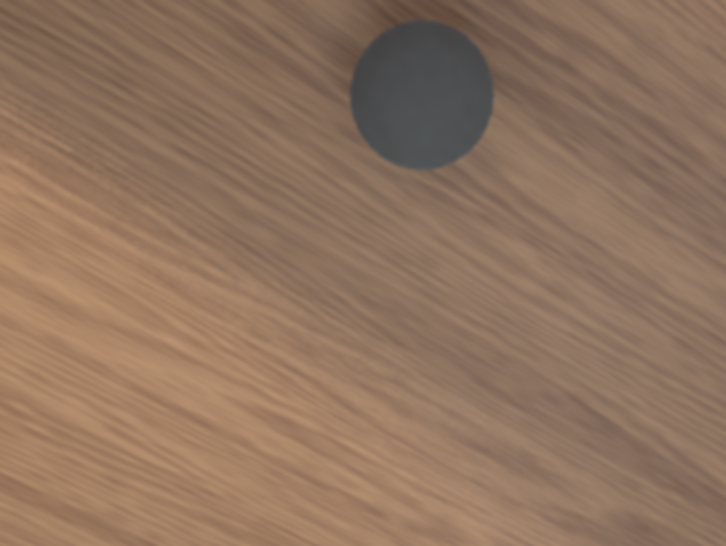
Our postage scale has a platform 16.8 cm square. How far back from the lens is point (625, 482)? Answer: 44 cm
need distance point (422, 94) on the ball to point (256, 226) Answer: 11.8 cm
